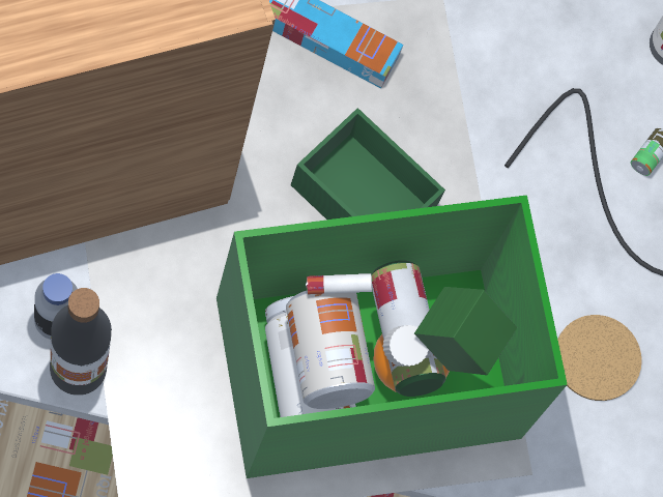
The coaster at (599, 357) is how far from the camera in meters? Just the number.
2.48
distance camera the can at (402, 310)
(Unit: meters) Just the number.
2.33
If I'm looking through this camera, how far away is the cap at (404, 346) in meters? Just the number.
2.28
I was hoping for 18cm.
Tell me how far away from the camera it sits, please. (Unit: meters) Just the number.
2.28
